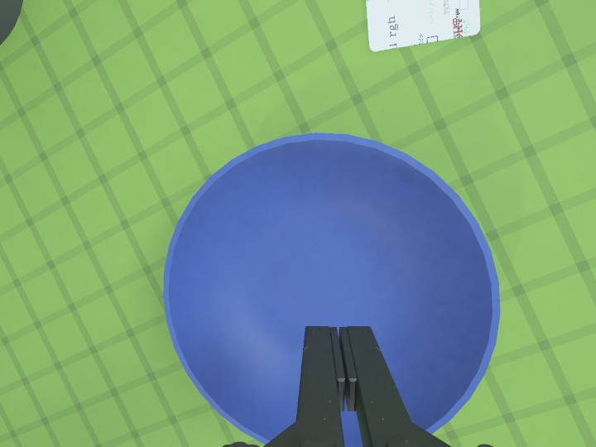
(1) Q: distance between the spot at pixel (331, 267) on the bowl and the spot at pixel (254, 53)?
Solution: roughly 12.8 cm
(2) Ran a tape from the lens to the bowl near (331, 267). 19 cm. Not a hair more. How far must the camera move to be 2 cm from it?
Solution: 17 cm
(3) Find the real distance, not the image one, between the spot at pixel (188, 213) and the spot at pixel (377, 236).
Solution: roughly 9.7 cm
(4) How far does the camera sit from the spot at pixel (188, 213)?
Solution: roughly 16 cm
